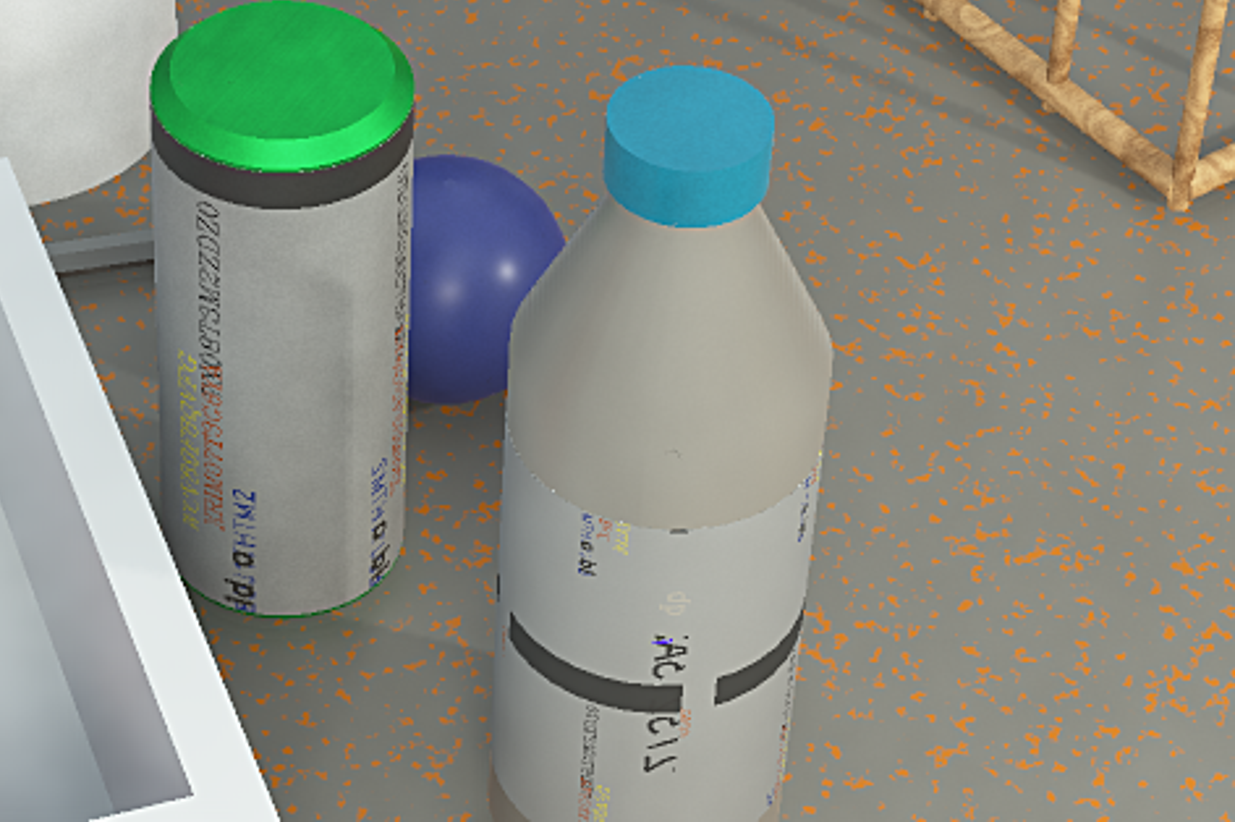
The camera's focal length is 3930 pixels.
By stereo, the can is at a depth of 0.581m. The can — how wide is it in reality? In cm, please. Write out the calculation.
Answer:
Depth = 58.1 cm, as given
Opposite edges: (158, 308), (406, 308)
Size in the image = 406 - 158 = 248 px
True size = depth · size in the image / focal length = 58.1 · 248 / 3930 = 3.7 cm
